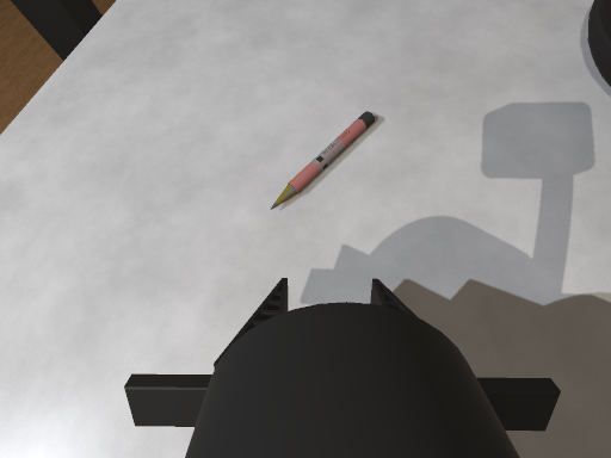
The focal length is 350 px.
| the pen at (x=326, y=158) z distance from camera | 258 mm |
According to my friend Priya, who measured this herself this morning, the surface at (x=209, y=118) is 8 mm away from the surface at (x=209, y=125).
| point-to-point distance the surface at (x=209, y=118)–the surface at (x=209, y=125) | 8 mm |
